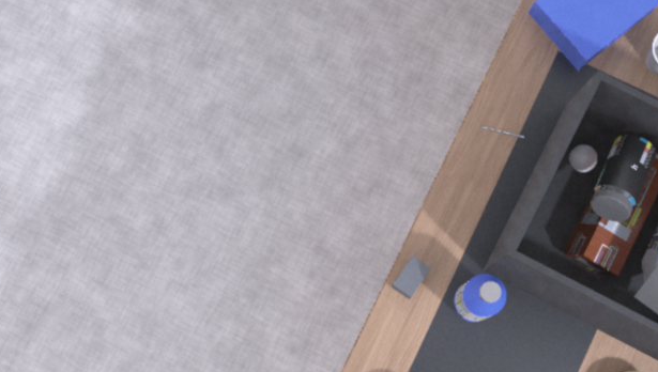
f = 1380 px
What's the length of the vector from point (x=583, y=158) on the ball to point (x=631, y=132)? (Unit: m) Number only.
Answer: 0.08
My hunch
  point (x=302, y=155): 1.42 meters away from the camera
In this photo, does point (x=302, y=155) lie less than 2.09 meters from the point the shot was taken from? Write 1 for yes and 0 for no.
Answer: 0
